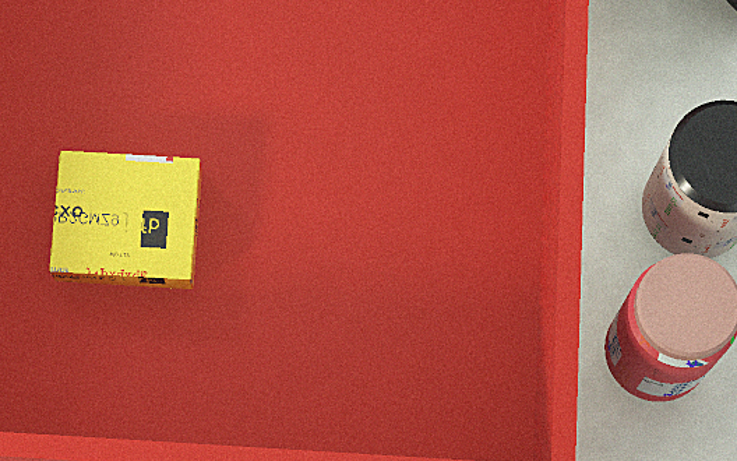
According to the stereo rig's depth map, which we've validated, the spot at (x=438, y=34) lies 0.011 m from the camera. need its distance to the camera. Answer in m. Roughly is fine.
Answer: It looks closer to 1.5 m, so I'd double-check that 0.011 m.
